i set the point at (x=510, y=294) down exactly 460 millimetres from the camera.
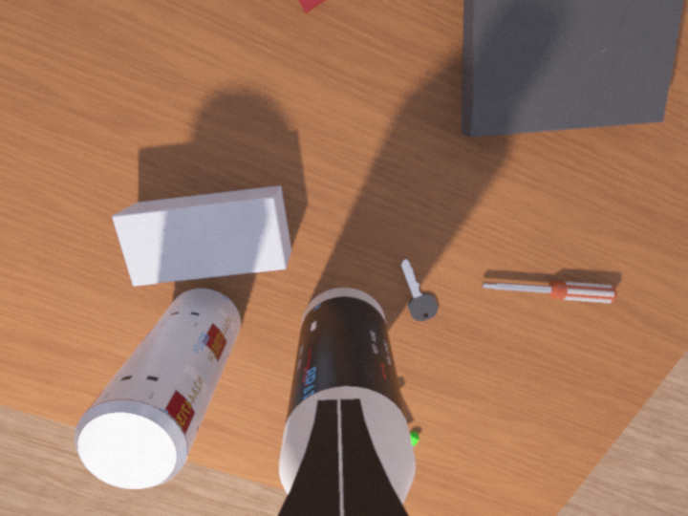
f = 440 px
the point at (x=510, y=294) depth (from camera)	460 millimetres
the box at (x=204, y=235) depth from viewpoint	379 millimetres
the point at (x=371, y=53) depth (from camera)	379 millimetres
